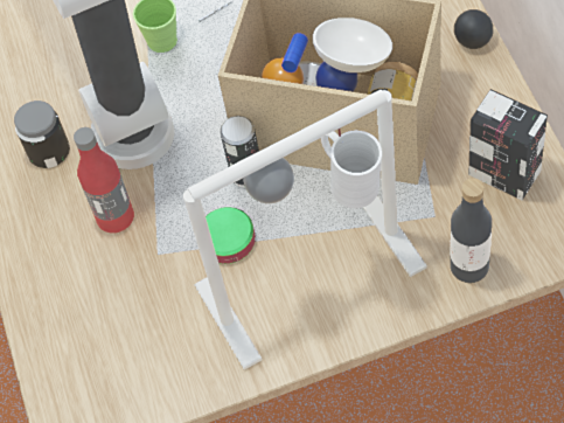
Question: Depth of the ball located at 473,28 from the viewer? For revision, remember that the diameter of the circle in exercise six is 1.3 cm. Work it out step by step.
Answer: Physical span ≈ 6.4 cm
Opposite edges: (454, 29), (493, 29)
Span in pixels = 493 - 454 = 39 px
Focal length ≈ 1370 px
Distance from the camera = focal length * physical span / span in pixels = 1370 * 6.4 / 39 = 224.8 cm
